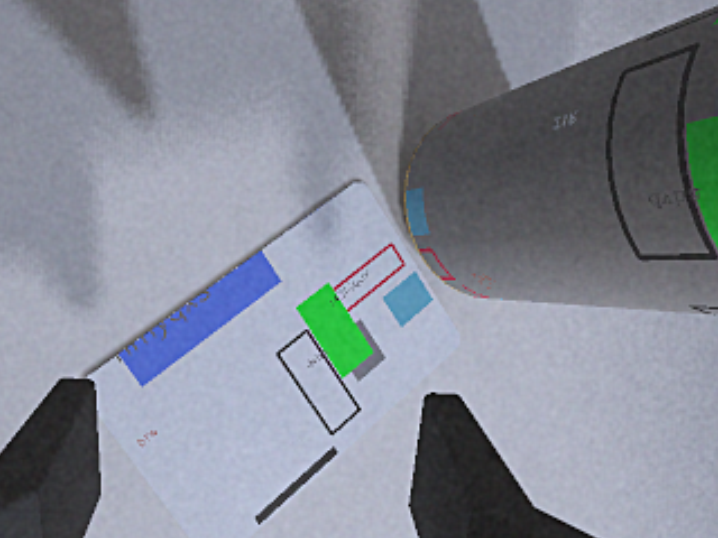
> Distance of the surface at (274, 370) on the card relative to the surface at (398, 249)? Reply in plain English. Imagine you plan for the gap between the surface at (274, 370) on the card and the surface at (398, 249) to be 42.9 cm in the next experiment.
I get 4.6 cm.
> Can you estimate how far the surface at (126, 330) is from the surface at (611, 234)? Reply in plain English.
About 9.9 cm.
